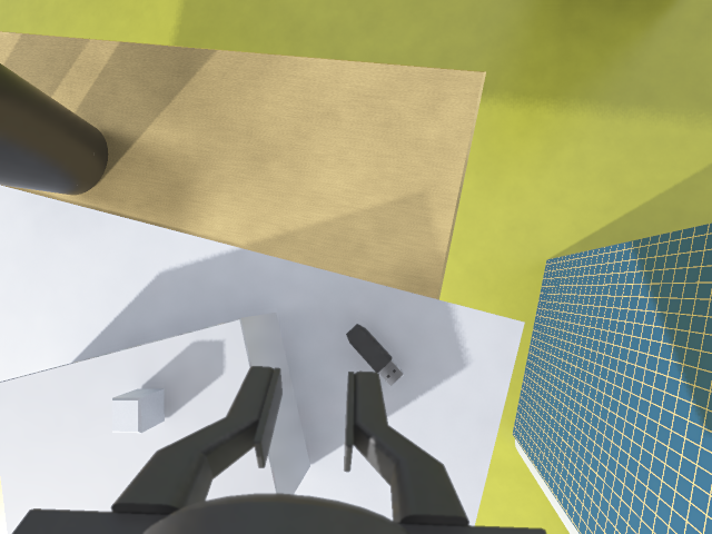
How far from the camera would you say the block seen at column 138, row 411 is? Maybe 17cm.
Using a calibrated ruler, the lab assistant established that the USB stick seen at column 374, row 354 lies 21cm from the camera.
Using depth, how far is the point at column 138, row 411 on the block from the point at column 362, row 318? 14cm
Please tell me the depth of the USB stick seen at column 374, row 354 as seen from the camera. Depth: 21cm.
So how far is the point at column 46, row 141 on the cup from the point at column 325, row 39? I get 116cm.
